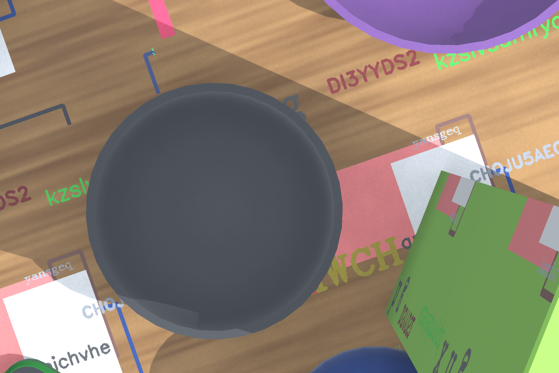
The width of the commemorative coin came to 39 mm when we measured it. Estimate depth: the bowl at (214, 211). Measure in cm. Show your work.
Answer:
True size ≈ 9.0 cm
Opposite edges: (86, 206), (342, 215)
Size in pixels = √((342 − 86)² + (215 − 206)²) = 256 px
Focal length ≈ 1690 px
Distance = focal length × true size ÷ size in pixels = 1690 × 9.0 ÷ 256 = 59.4 cm
